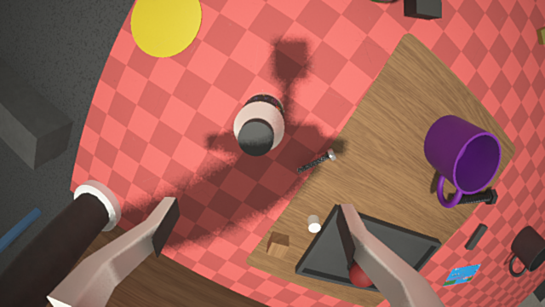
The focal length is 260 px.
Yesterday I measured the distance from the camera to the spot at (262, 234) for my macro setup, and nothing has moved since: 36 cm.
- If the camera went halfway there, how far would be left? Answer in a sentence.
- Going by the figure you gave, it's 18 cm.
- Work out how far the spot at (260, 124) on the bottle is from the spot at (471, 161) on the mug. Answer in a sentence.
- I get 28.3 cm.
